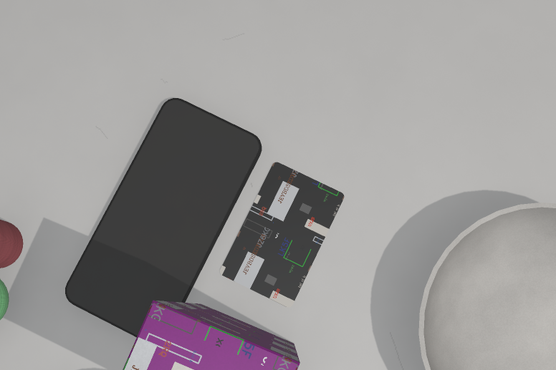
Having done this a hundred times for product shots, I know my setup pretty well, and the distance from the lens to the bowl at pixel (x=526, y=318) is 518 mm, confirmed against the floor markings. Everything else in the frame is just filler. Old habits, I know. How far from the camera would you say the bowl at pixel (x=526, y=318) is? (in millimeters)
518 mm
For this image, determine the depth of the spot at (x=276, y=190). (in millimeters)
~538 mm
